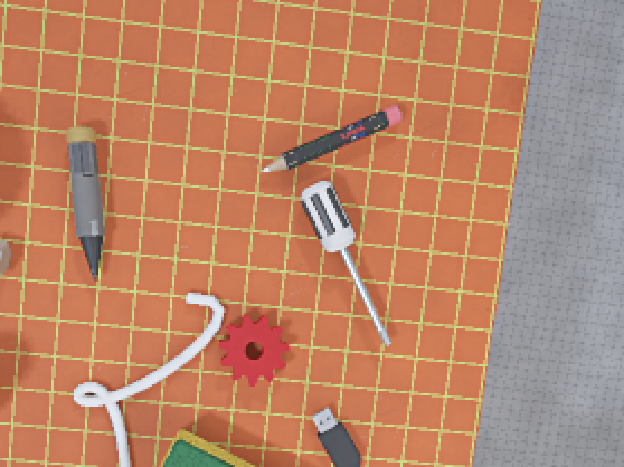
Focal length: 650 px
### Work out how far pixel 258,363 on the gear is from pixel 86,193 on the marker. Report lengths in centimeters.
14.1 centimetres

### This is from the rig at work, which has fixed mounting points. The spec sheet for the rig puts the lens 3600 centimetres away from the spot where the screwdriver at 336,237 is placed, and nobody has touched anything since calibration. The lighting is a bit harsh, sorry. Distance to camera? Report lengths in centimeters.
Roughly 38.9 centimetres. The 3600 centimetres figure must have the wrong number or unit.

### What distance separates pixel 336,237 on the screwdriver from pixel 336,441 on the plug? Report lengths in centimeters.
12.5 centimetres

